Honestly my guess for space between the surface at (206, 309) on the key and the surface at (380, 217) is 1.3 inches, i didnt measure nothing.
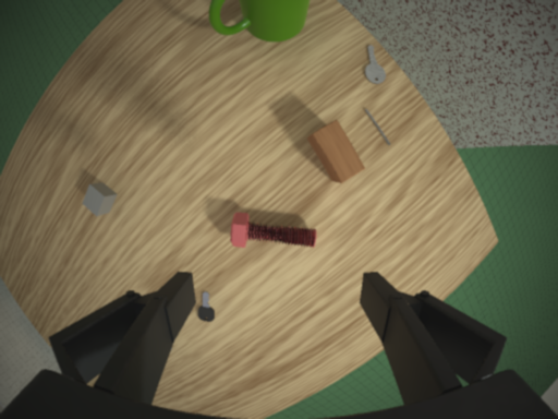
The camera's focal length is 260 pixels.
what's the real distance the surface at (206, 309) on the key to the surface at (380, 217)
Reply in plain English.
Taking depth into account, the surface at (206, 309) on the key and the surface at (380, 217) are 9 inches apart.
